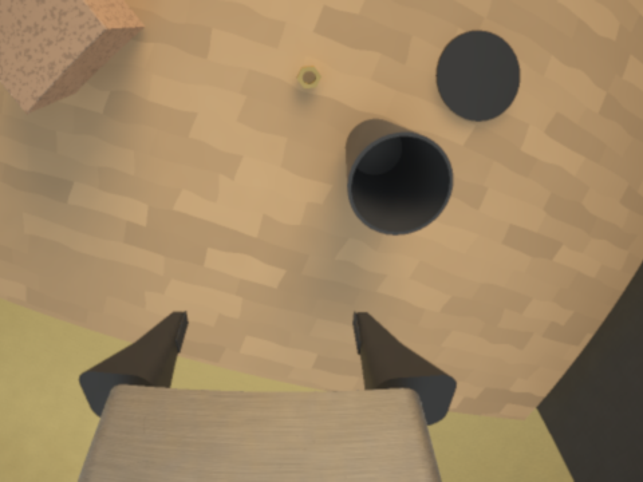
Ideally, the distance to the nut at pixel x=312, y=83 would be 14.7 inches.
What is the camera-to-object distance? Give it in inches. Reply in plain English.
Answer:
The depth is 14.8 inches.
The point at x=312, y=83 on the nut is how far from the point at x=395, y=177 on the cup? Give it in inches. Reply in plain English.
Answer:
Close to 4.6 inches.
